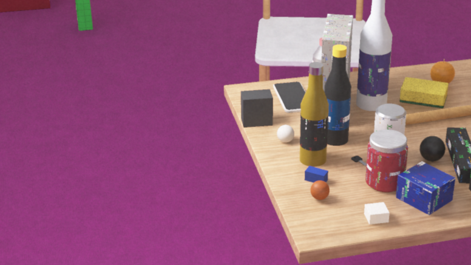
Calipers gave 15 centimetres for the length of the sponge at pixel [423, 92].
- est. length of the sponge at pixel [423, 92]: 15 centimetres
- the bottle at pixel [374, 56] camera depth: 268 centimetres
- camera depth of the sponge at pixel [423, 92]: 279 centimetres
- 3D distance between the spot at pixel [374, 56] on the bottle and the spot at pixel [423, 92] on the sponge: 23 centimetres
